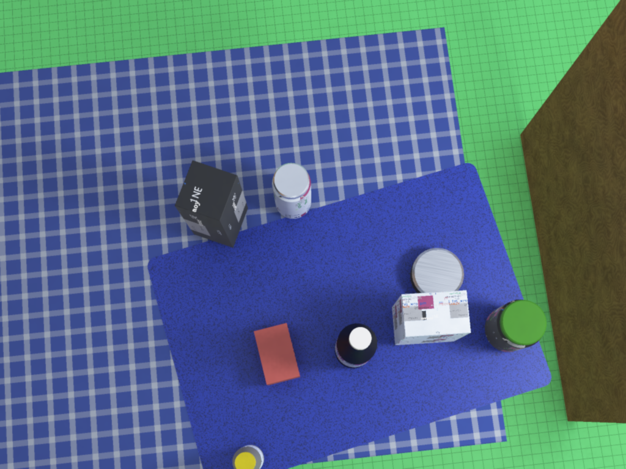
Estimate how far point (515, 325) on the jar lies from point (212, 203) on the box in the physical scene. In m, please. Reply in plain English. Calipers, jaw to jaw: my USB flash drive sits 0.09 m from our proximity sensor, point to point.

roughly 0.49 m

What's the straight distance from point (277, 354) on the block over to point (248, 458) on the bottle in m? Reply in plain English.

approx 0.18 m

